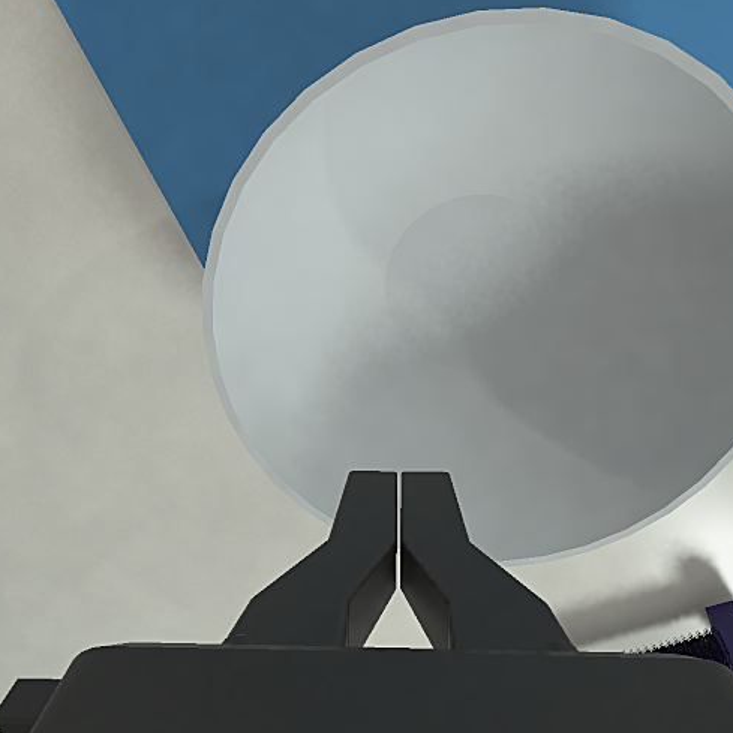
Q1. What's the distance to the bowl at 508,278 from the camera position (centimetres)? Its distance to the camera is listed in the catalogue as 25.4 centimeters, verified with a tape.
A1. The stated value is 25.4 centimeters.

